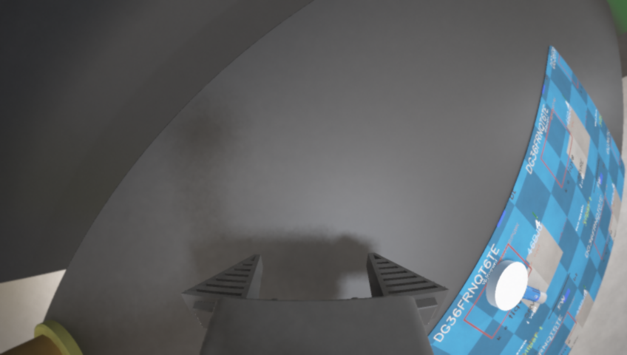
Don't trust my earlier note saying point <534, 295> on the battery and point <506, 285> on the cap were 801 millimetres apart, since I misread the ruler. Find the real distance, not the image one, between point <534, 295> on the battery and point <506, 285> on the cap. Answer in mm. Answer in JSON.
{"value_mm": 58}
